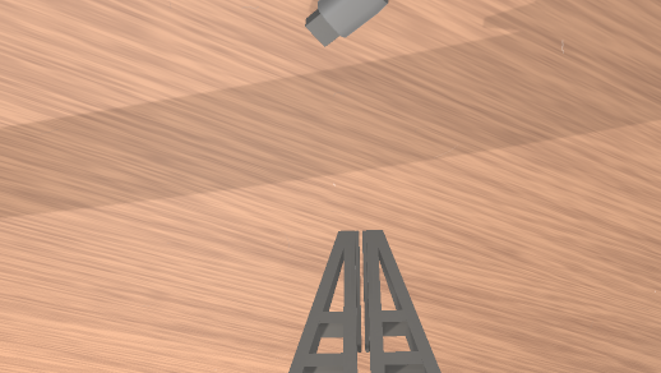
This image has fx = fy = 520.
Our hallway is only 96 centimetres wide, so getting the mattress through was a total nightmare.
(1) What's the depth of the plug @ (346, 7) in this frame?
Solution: 20.3 centimetres
